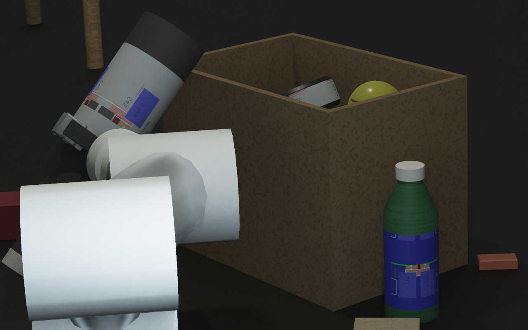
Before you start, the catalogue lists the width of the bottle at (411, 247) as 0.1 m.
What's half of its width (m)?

0.05

